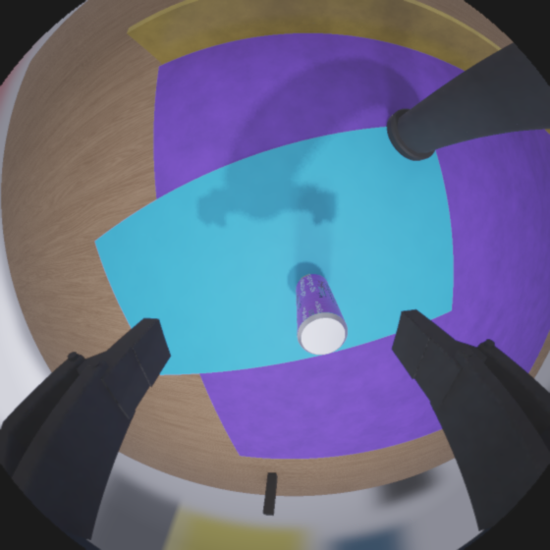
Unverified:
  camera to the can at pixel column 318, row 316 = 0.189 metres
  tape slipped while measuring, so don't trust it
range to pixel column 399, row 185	0.263 metres
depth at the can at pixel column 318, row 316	0.194 metres
